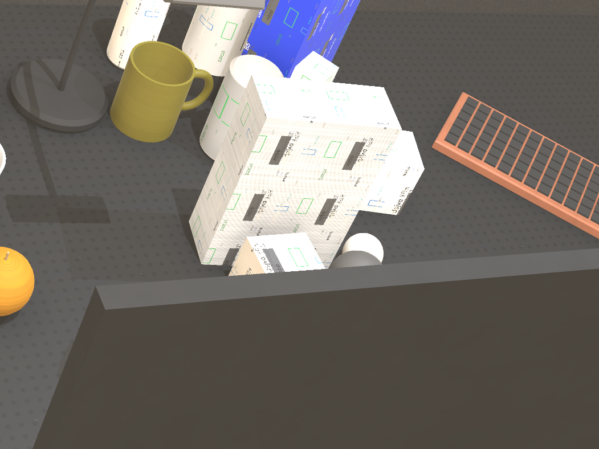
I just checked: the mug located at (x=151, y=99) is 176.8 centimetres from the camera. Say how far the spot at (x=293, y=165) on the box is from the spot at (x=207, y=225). 13.2 centimetres
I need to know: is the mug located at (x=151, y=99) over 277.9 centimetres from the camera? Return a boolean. false
